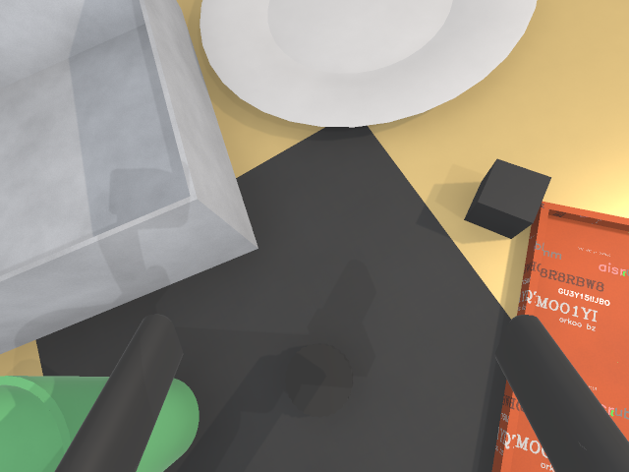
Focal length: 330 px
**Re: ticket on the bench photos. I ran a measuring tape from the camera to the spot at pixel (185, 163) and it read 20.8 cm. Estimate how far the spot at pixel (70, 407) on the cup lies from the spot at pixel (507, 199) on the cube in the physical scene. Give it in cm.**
29.1 cm

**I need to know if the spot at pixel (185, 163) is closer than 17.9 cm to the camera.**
No

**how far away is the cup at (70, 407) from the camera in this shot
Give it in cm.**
15.7 cm

